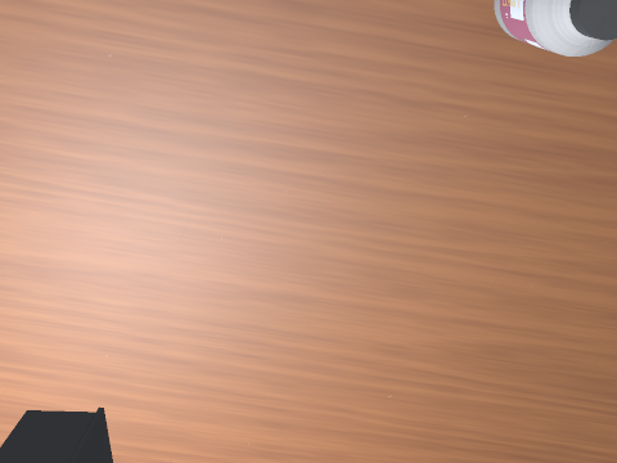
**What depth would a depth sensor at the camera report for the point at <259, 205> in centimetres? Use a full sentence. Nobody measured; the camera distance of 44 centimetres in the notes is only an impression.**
The camera sees the point at <259, 205> at a depth of 44.7 centimetres.

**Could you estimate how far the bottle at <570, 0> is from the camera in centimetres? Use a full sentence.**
Seen from the camera, the bottle at <570, 0> lies at a depth of 29.6 centimetres.

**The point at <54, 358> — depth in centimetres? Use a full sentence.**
Relative to the camera, the point at <54, 358> sits at a depth of 50.6 centimetres.

